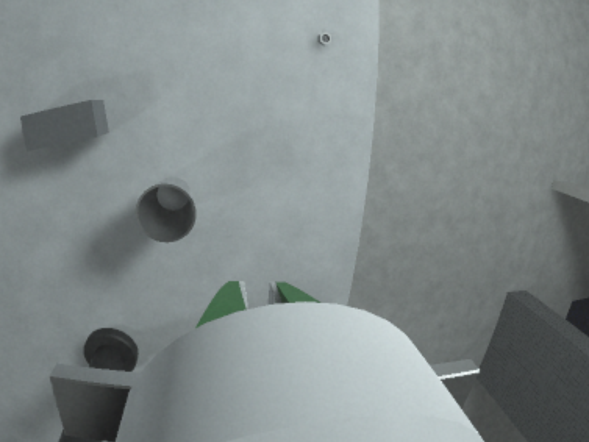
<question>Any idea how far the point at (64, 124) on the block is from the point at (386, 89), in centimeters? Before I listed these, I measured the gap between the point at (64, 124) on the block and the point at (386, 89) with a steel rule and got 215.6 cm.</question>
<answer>215.6</answer>
